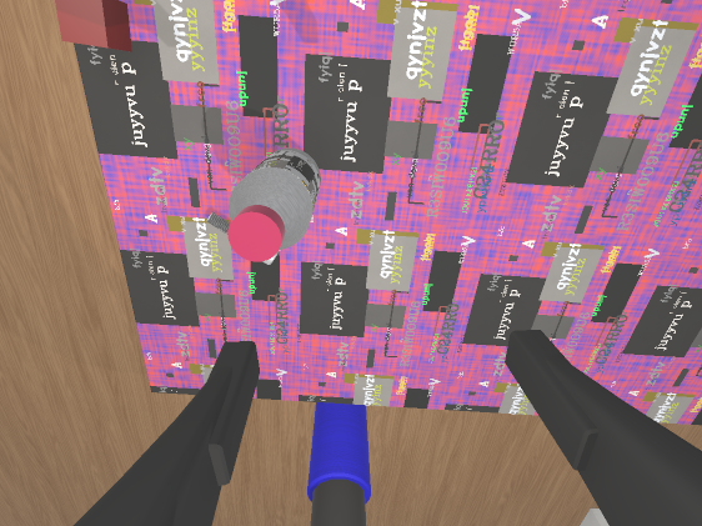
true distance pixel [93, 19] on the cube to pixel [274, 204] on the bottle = 0.19 m.
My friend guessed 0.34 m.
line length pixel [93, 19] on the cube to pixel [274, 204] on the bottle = 0.19 m.
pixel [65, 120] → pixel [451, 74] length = 1.32 m.
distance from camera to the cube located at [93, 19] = 0.24 m.
